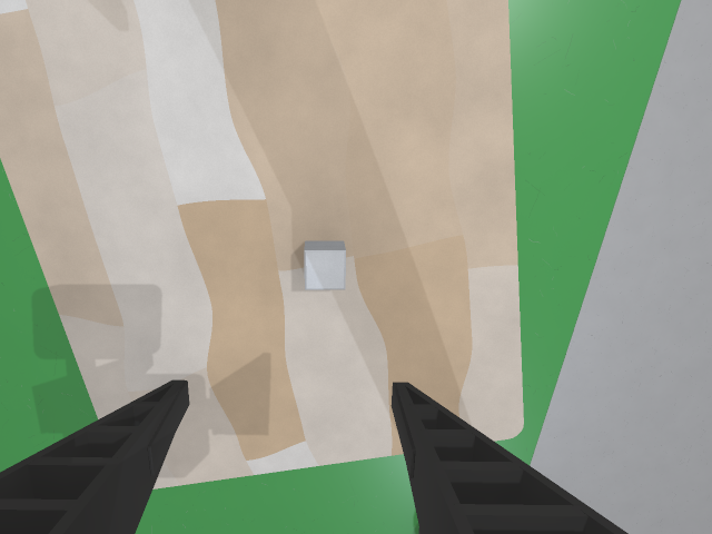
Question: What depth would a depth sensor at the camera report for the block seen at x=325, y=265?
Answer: That's 10.6 inches.

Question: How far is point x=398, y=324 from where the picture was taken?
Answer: Depth: 12.3 inches.

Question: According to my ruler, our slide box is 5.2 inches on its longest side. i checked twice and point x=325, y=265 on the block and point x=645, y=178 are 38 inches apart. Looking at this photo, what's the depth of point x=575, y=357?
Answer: The camera is 43.3 inches from point x=575, y=357.

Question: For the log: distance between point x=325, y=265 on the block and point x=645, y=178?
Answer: Straight line: 38 inches.

